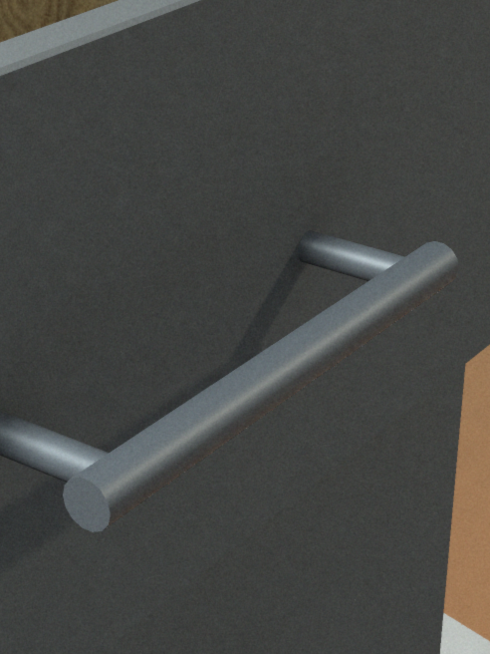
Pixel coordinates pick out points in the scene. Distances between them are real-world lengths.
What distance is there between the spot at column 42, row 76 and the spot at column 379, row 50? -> approximately 5 inches
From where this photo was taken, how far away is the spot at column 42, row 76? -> approximately 12.1 inches
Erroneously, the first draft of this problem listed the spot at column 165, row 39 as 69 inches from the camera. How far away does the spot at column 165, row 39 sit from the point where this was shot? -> approximately 13.2 inches
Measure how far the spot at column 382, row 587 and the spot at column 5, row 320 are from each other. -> approximately 10.8 inches
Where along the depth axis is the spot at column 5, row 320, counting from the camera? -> approximately 12.4 inches
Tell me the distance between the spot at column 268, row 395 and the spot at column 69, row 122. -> approximately 2.6 inches
